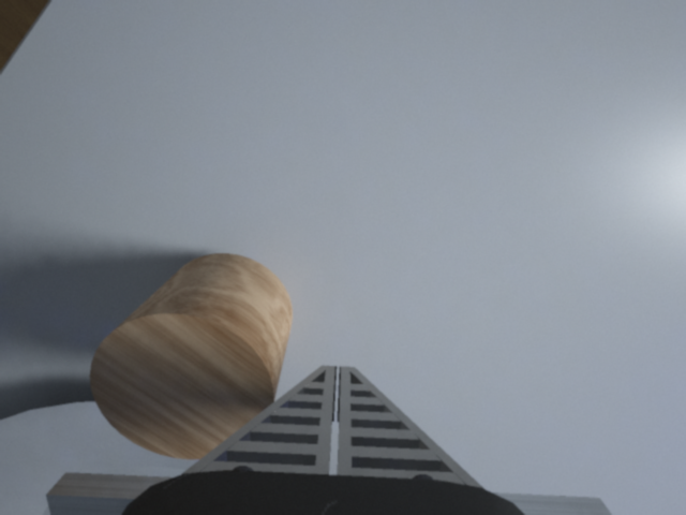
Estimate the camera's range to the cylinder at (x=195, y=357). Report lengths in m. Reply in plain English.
0.107 m from the camera.
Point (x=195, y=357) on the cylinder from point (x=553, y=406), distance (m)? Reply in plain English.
Close to 0.175 m.
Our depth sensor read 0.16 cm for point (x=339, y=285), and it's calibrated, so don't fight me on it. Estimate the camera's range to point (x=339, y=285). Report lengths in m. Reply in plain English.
It looks closer to 0.156 m, so I'd double-check that 0.16 cm.
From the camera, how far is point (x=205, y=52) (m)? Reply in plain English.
Roughly 0.124 m.
